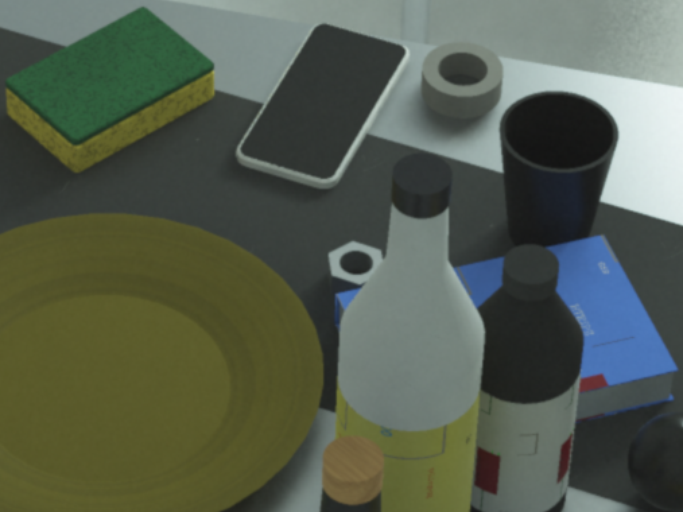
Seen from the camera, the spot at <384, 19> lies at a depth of 3.34 metres.
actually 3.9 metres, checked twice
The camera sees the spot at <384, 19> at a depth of 3.9 metres.
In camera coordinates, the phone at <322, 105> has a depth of 2.52 metres.
